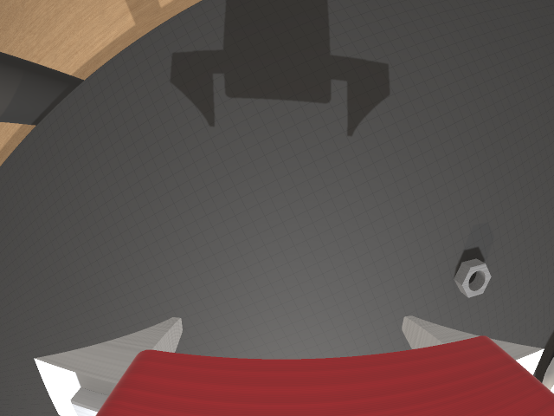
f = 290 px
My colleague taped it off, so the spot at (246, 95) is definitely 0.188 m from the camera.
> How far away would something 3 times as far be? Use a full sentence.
Going by the figure you gave, it's 0.564 m.
